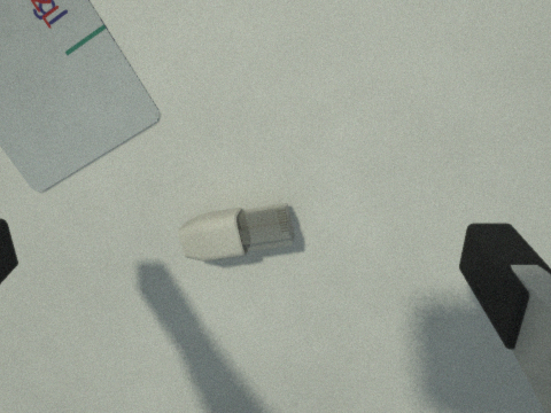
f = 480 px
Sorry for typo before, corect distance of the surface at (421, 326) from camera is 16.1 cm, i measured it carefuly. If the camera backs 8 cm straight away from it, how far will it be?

It works out to 24.1 cm.

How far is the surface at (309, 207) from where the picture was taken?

That's 15.1 cm.

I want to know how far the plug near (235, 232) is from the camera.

The camera is 14.4 cm from the plug near (235, 232).

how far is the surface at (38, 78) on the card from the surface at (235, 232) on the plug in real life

It comes to 7.7 cm.

